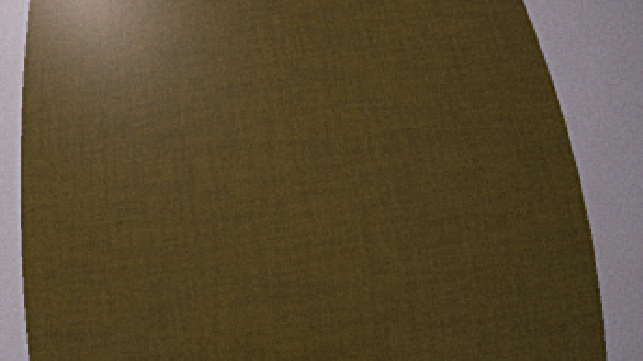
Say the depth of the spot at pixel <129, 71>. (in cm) 18.1cm
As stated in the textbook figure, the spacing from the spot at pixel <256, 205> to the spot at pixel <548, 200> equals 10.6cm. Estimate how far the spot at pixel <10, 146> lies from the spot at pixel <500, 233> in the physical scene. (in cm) 19.2cm
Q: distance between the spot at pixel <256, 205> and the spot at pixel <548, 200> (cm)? 10.6cm
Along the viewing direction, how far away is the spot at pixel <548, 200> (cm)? 17cm
